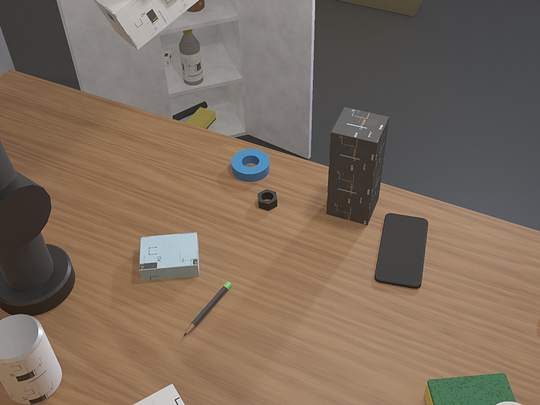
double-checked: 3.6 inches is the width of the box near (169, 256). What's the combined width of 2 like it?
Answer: 7.2 inches
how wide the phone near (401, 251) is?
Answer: roughly 2.8 inches
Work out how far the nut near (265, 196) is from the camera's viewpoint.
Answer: roughly 45.9 inches
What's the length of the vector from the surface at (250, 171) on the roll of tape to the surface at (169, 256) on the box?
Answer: roughly 9.4 inches
